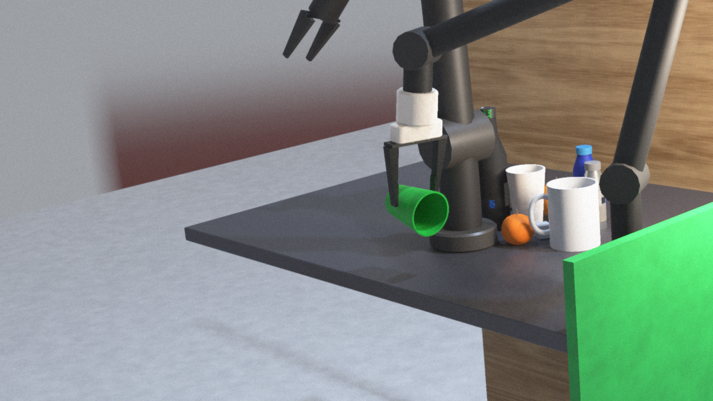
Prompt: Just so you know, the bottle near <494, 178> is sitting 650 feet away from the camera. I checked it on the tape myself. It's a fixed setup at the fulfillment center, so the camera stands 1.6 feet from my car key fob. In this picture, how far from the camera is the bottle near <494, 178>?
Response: I think there's been a mix-up: it looks like 7.4 feet, not 650 feet.

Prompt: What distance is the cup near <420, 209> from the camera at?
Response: 6.7 feet

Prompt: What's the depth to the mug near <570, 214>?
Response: 6.8 feet

